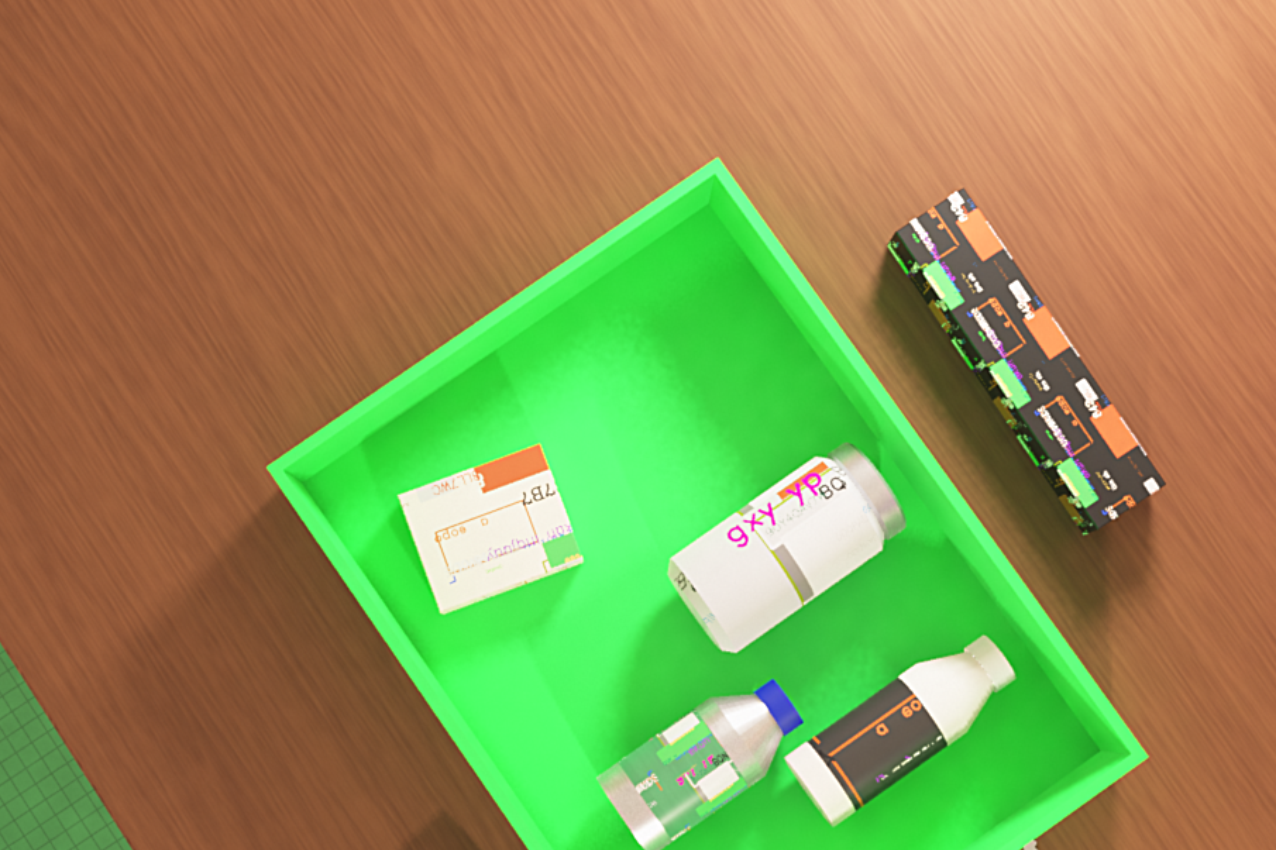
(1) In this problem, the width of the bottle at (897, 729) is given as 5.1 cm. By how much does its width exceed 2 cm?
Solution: That would be 3.1 cm.
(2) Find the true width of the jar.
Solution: Width-wise, the jar comes in at 7.1 cm.
